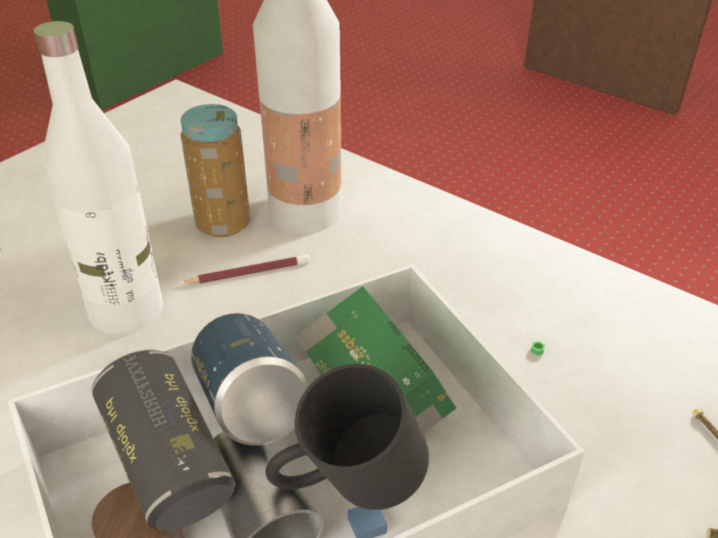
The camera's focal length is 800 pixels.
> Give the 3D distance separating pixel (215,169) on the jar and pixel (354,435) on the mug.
0.378 m
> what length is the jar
0.148 m
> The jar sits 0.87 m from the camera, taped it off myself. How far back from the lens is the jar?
0.87 m
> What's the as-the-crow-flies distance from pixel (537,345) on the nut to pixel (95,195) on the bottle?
0.443 m
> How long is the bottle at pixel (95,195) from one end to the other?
0.304 m
